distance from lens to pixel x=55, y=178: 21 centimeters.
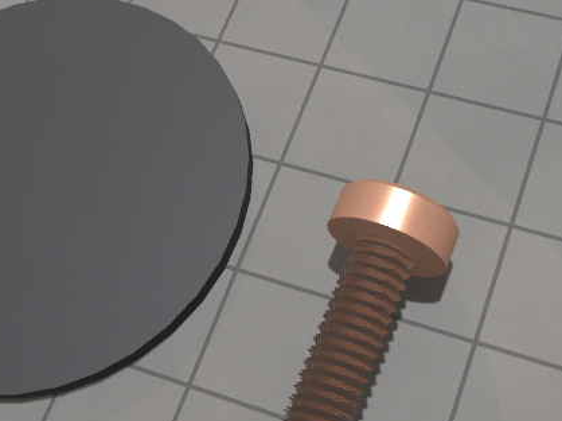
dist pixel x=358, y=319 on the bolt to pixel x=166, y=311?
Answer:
5 centimeters
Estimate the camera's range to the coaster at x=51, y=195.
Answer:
20.8 centimeters
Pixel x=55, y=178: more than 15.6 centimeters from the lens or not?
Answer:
yes
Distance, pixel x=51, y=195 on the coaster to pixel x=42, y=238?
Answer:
1.2 centimeters
